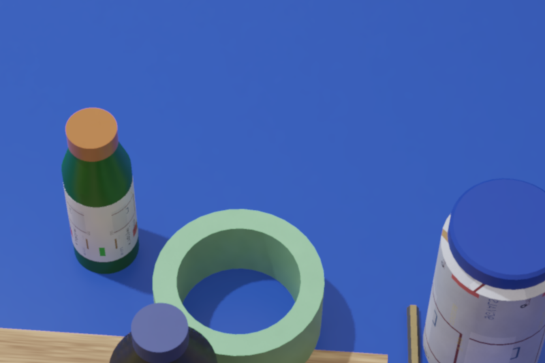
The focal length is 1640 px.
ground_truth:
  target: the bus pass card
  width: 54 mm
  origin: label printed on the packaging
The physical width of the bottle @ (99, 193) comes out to 41 mm.
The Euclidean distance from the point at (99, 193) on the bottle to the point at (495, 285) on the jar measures 247 mm.
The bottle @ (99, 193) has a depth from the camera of 983 mm.
